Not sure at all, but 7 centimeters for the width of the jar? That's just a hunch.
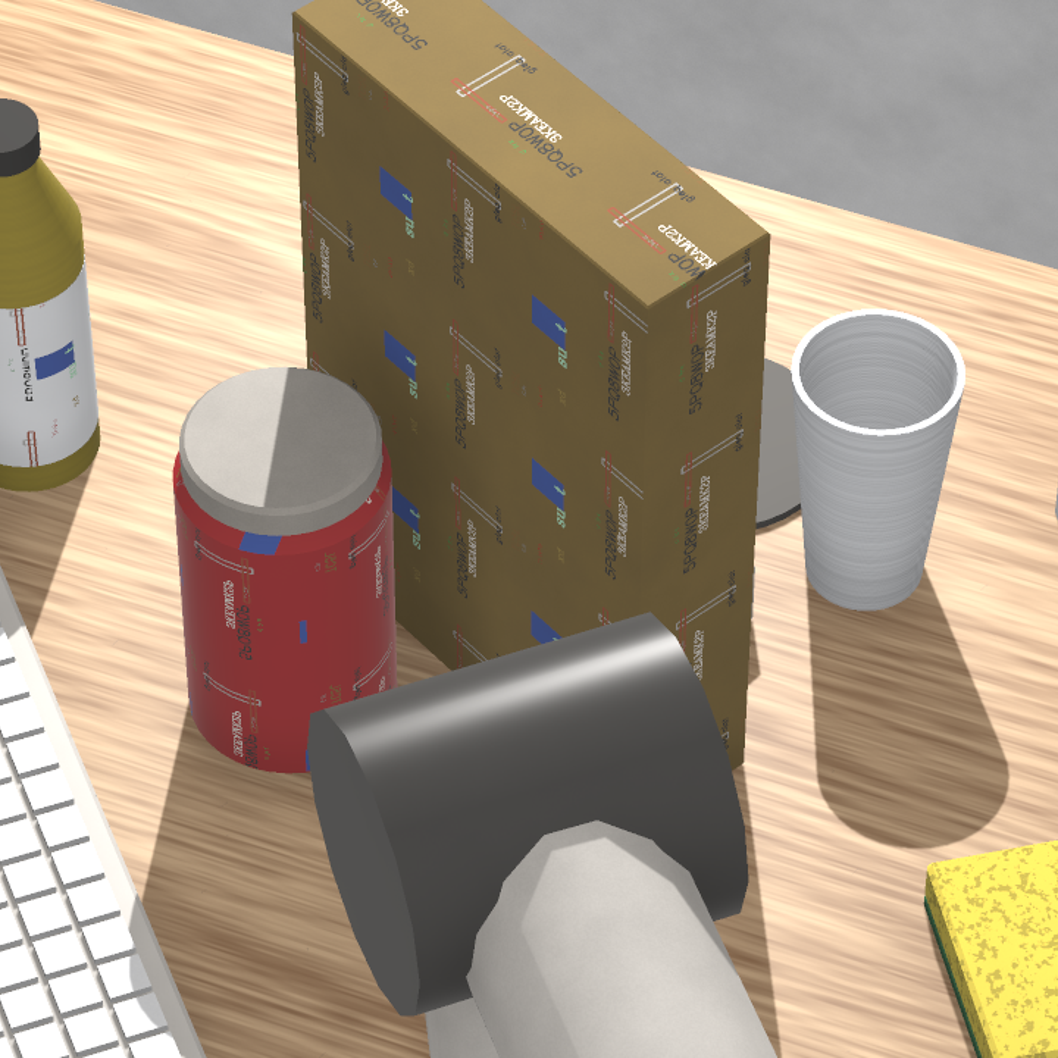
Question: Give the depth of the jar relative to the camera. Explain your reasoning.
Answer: Real size ~ 8.0 cm
Endpoints: (180, 573), (393, 567)
Size in pixels = sqrt((393 - 180)**2 + (573 - 567)**2) = 213 px
Focal length ~ 5280 px
Distance from the camera = focal length * real size / size in pixels = 5280 * 8.0 / 213 = 198.3 cm
